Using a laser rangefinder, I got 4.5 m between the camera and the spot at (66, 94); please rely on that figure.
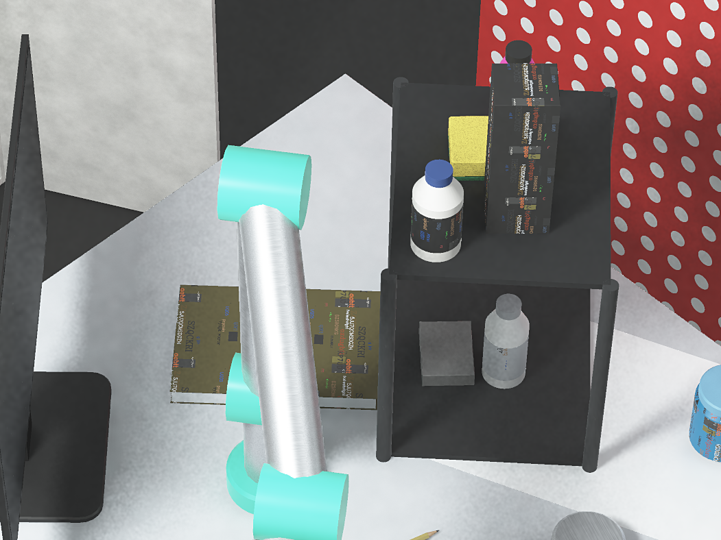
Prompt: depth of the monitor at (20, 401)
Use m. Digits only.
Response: 3.23

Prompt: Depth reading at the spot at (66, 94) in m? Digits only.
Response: 4.5

